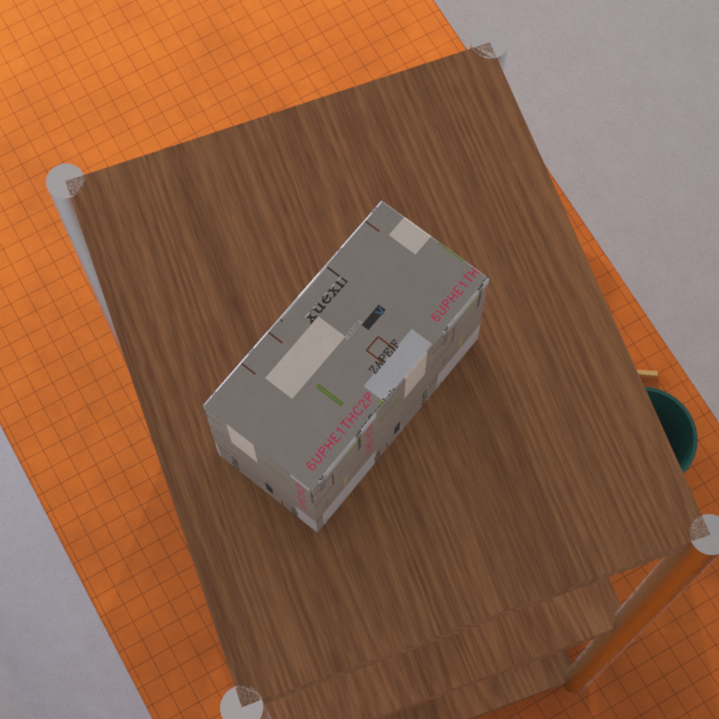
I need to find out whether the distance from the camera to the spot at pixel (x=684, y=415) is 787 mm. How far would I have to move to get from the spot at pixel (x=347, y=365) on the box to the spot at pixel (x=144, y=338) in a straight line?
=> I'd say 136 mm.
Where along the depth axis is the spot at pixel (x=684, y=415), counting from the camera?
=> Close to 1205 mm.
